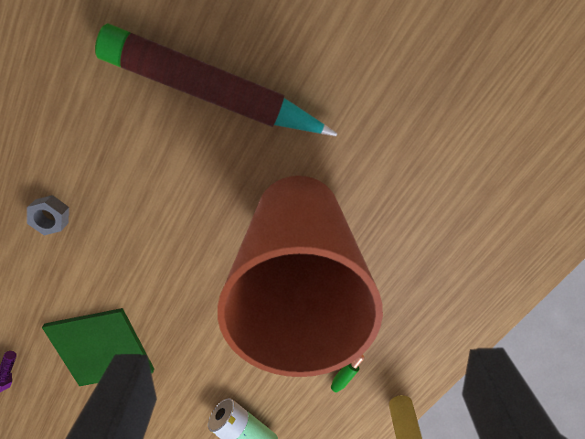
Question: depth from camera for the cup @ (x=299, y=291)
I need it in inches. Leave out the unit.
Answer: 10

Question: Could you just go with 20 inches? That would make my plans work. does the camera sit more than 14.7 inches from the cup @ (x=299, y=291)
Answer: No.

